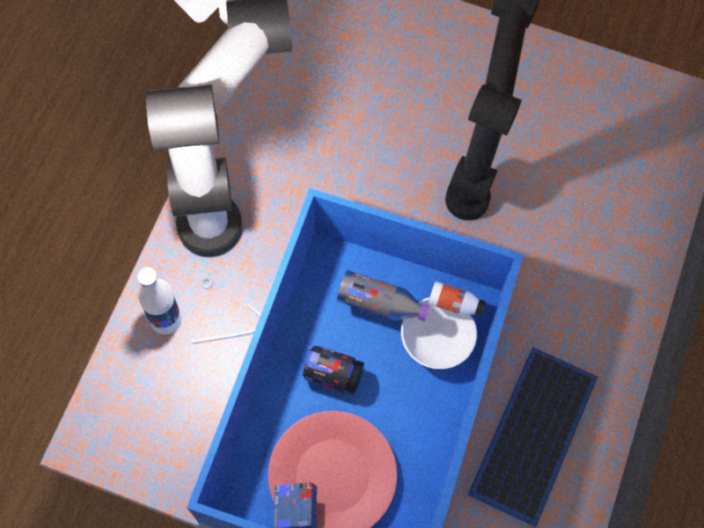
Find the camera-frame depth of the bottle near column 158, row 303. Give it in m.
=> Measured from the camera, the bottle near column 158, row 303 is 1.93 metres away.
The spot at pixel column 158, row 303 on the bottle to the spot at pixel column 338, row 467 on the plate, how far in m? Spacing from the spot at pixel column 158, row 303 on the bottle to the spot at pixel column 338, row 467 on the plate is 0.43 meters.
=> The direct distance between the spot at pixel column 158, row 303 on the bottle and the spot at pixel column 338, row 467 on the plate works out to 0.43 metres.
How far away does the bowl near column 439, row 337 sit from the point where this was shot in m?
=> Relative to the camera, the bowl near column 439, row 337 sits at a depth of 2.06 metres.
